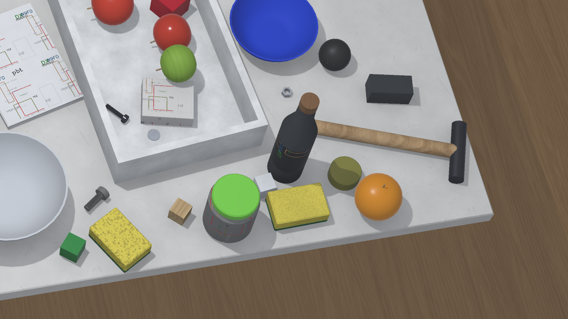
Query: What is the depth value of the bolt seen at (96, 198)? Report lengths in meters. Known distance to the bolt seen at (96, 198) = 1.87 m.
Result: 1.87 m
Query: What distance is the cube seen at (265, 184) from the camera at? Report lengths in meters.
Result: 1.91 m
